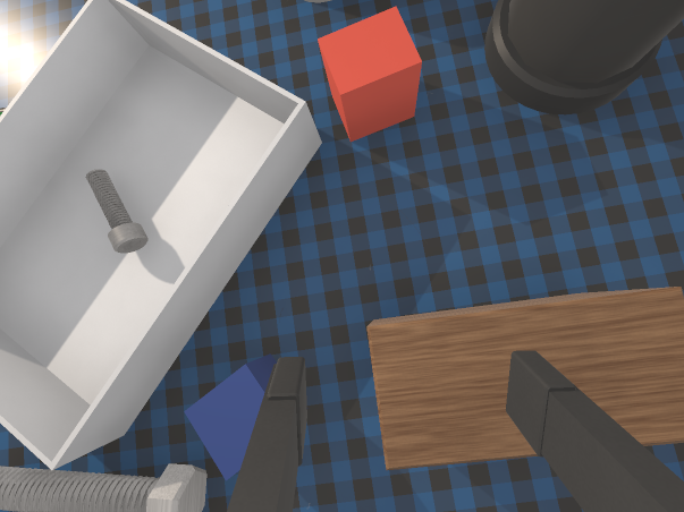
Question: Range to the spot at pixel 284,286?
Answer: 8.3 inches.

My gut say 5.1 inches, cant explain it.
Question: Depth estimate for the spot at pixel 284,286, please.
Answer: 8.3 inches.

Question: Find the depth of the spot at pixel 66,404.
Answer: 8 inches.

